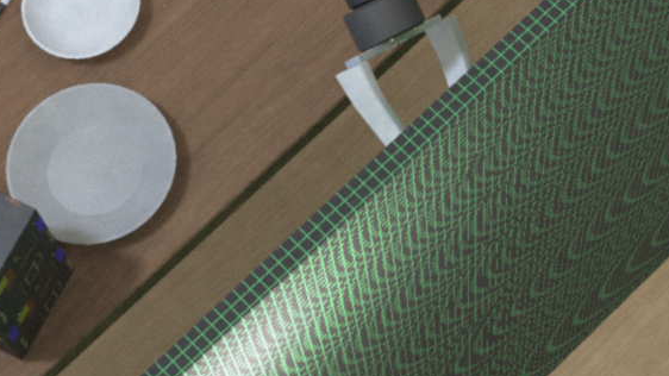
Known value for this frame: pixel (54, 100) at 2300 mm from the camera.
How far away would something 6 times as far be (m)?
13.8 metres
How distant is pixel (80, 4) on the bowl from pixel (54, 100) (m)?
0.15 metres
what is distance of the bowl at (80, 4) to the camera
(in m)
2.37 metres
